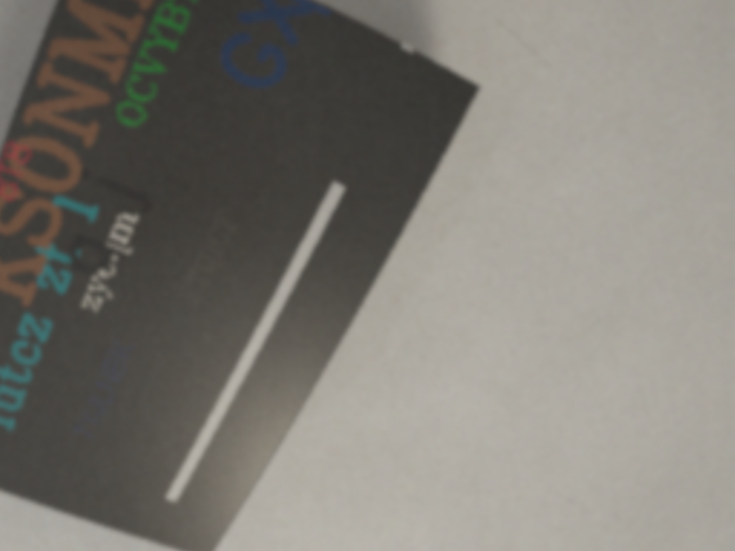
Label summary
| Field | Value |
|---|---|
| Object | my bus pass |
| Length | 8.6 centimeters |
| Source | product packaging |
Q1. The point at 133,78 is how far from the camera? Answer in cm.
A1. The distance from the camera to the point at 133,78 is 14.7 centimeters.

